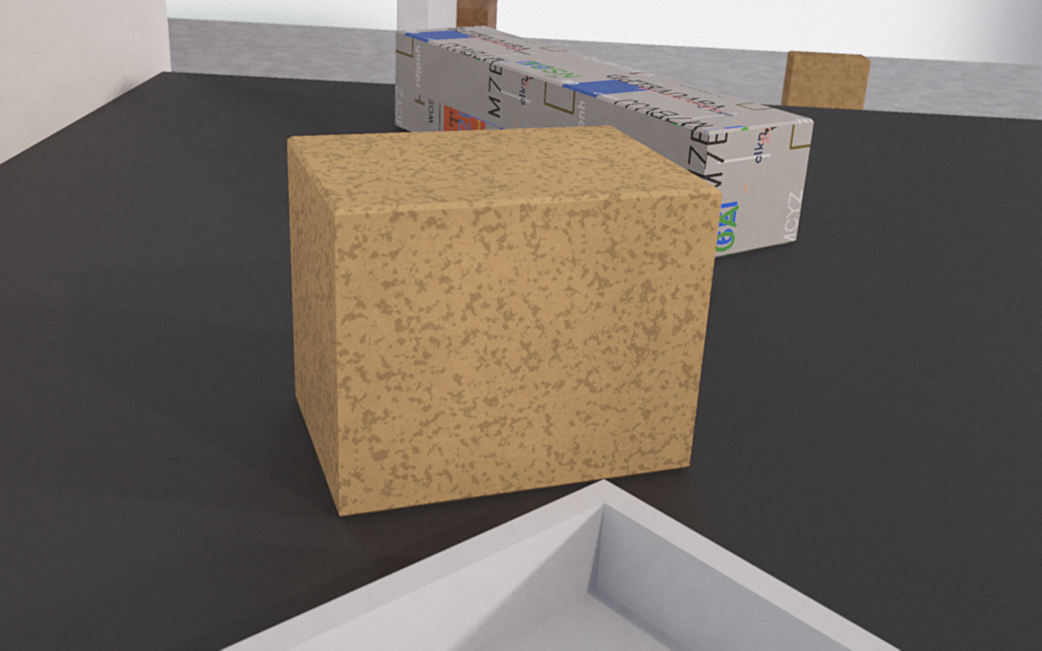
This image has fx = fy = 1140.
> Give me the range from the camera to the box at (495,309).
~7.5 inches
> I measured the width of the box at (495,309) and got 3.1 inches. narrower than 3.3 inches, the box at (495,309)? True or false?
True
